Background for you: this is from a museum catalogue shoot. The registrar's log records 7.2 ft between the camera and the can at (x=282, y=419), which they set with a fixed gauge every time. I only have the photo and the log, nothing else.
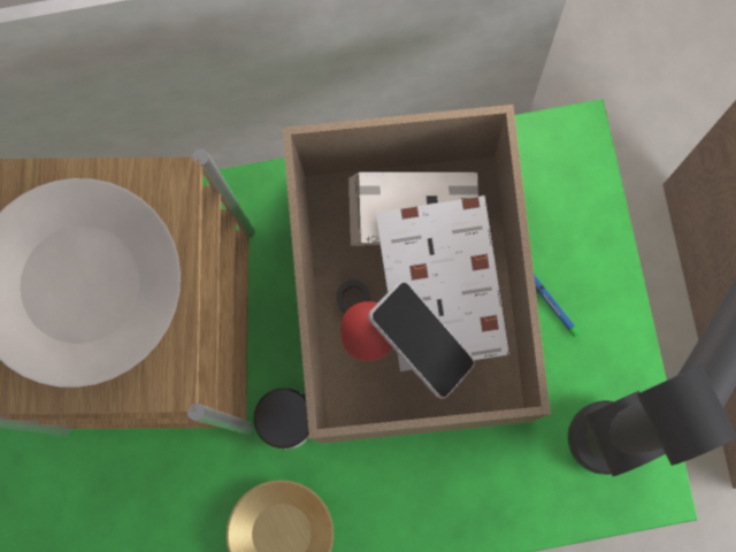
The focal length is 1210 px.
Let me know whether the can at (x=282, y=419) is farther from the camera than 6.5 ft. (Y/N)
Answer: Y
